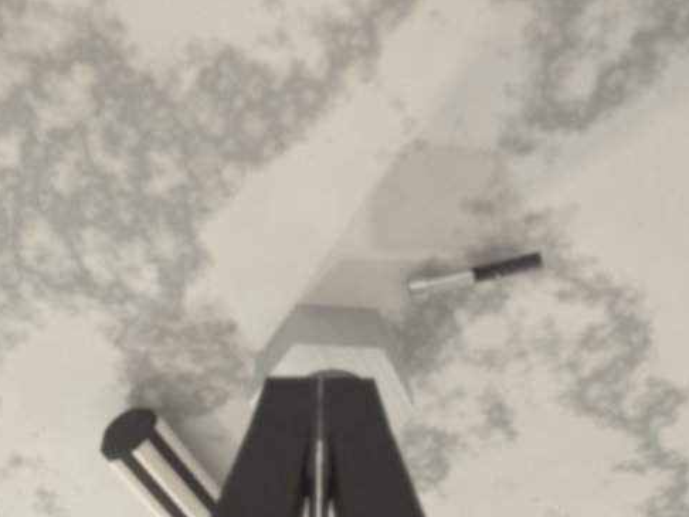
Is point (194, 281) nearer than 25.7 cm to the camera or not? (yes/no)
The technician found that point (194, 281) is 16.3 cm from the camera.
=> yes
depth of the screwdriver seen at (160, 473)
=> The depth is 16.9 cm.
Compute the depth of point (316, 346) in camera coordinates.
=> 14.9 cm.
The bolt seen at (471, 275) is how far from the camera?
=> 15.8 cm.
